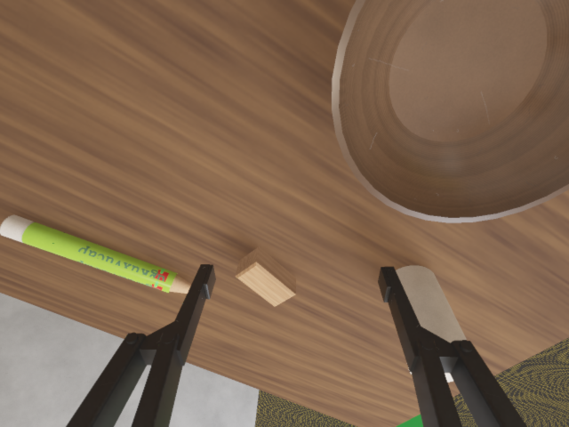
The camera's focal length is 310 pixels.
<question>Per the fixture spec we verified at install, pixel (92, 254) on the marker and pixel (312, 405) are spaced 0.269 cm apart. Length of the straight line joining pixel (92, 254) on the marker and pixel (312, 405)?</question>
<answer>I think there's been a mix-up: it looks like 0.269 m, not 0.269 cm.</answer>
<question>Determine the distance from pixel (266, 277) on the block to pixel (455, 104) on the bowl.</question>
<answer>0.147 m</answer>
